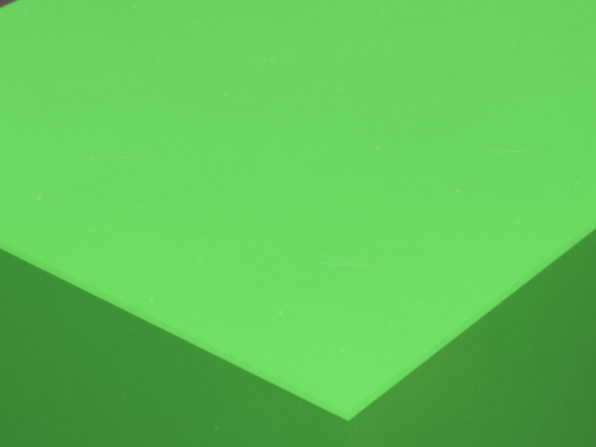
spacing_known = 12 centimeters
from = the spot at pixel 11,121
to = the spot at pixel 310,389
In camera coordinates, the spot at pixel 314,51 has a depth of 51 centimeters.
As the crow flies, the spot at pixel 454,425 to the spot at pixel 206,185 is 8 centimeters.
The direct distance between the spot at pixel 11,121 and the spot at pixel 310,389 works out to 12 centimeters.
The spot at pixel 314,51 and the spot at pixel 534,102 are 6 centimeters apart.
